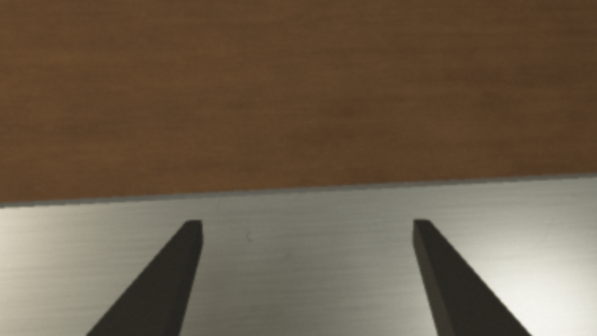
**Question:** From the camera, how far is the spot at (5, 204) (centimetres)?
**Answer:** 21.4 cm or so.

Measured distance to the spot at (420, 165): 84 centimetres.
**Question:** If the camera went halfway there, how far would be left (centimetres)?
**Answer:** Going by the figure you gave, it's 42 cm.

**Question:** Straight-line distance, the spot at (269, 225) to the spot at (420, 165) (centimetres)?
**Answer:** I get 64.6 cm.

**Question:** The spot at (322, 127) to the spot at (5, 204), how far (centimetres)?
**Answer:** Straight line: 63.7 cm.

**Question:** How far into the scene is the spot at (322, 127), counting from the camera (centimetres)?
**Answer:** 83.1 cm from the camera.

